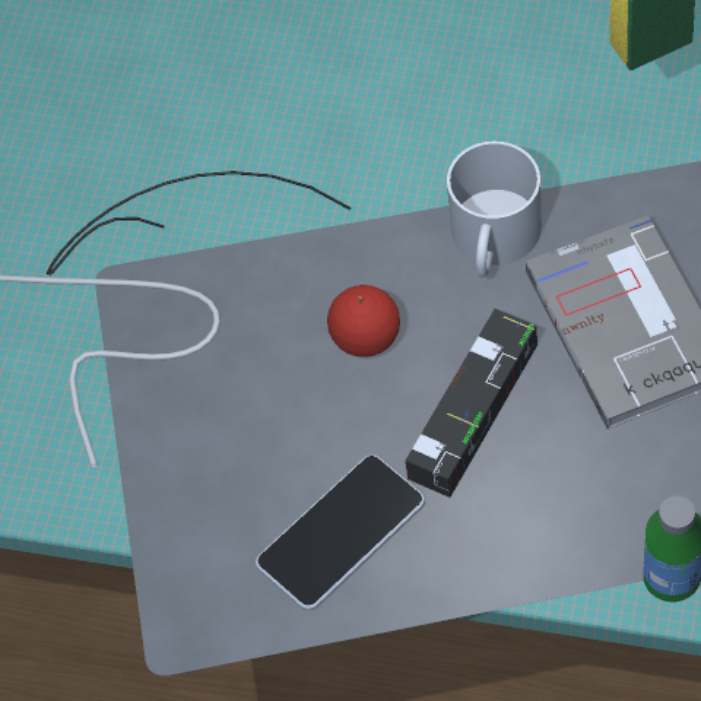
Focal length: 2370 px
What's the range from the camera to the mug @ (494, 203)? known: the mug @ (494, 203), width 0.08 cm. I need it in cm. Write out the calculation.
0.08 cm can't be right, so I'll go by the picture.
Actual size ≈ 8.5 cm
Opposite edges: (450, 211), (540, 207)
Size in pixels = √((540 - 450)² + (211 - 207)²) = 90 px
Distance from the camera = focal length × actual size / size in pixels = 2370 × 8.5 / 90 = 223.8 cm
